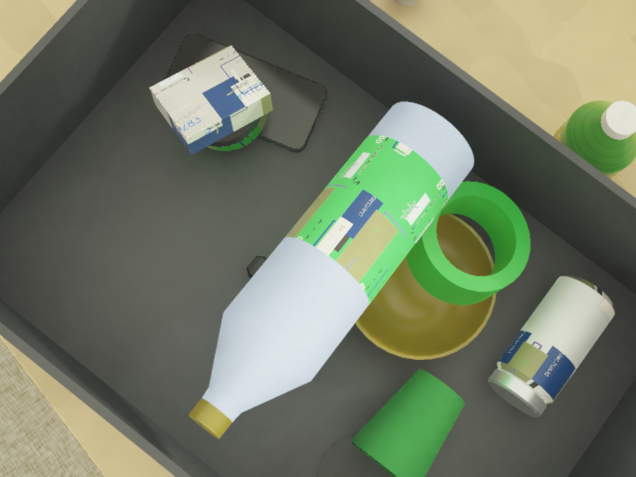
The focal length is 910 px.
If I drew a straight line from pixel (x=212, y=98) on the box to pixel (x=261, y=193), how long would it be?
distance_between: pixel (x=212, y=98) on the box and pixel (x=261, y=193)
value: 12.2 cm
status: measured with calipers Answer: 12.2 cm
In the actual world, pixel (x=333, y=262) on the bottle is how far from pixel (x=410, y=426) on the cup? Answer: 18.4 cm
